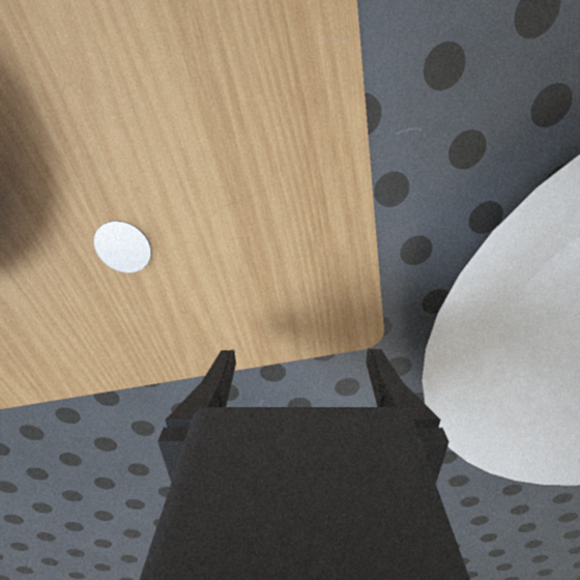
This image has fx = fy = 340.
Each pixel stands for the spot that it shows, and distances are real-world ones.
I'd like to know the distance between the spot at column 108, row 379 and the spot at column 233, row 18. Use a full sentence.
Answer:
A string stretched from the spot at column 108, row 379 to the spot at column 233, row 18 would measure 19 cm.
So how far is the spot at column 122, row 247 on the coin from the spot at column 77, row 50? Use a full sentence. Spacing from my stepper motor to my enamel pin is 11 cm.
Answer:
The 3D distance between the spot at column 122, row 247 on the coin and the spot at column 77, row 50 comes to 7 cm.
